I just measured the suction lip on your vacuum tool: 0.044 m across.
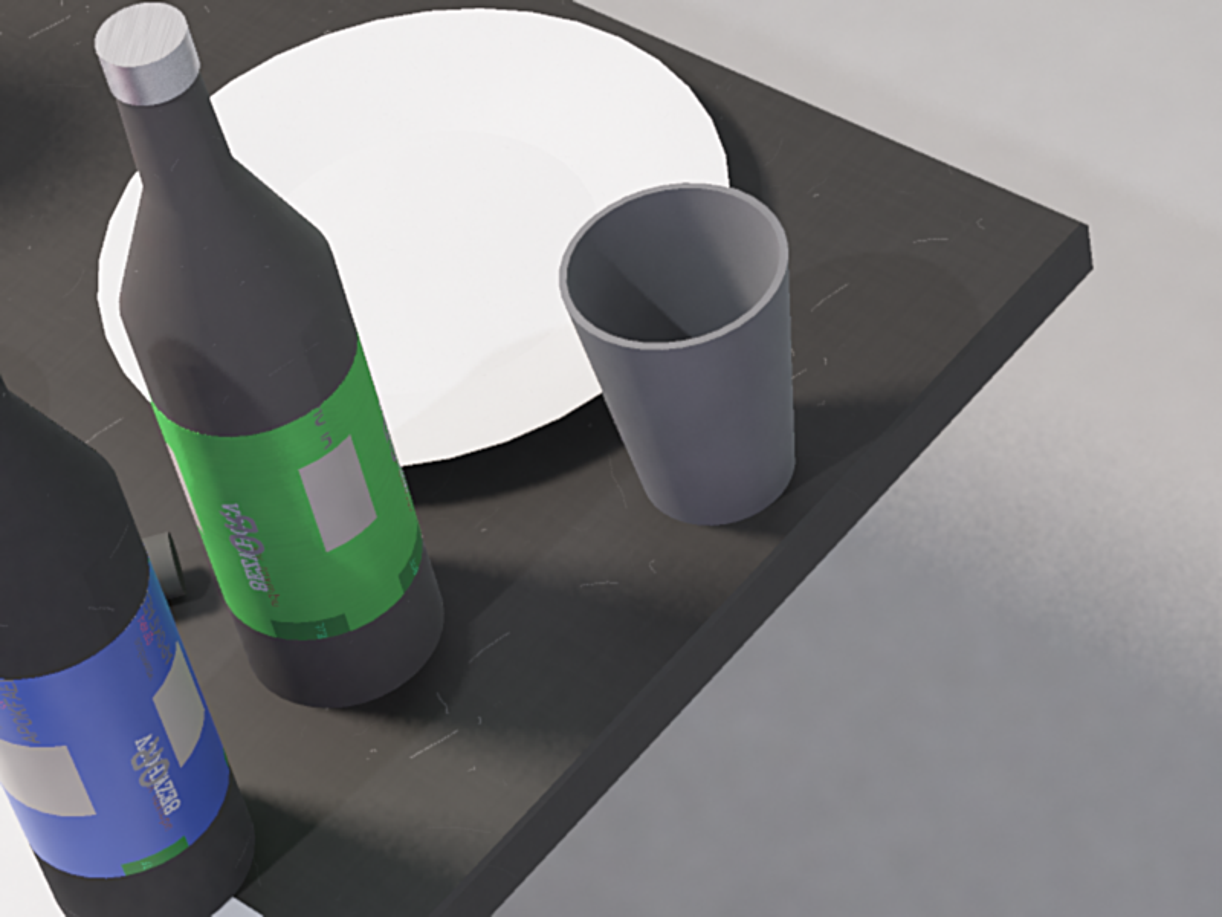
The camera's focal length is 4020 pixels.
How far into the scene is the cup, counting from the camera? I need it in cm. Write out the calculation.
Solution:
True size ≈ 7.4 cm
Opposite edges: (604, 392), (788, 312)
Size in the image = sqrt((788 - 604)^2 + (392 - 312)^2) = 201 px
Distance from the camera = focal length * true size / size in the image = 4020 * 7.4 / 201 = 148.0 cm
